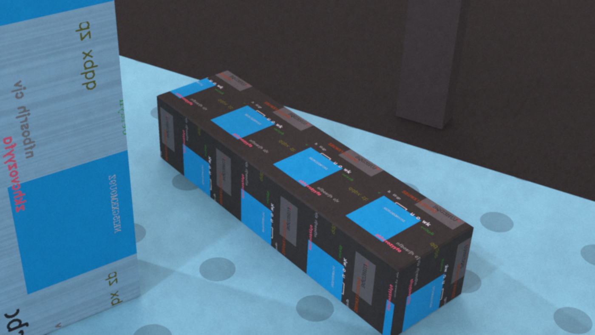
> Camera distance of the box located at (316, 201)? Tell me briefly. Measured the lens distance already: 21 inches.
Based on your figure, 21 inches.
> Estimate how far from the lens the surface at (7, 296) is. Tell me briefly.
18.9 inches from the camera.
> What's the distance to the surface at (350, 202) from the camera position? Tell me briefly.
It's 21 inches away.
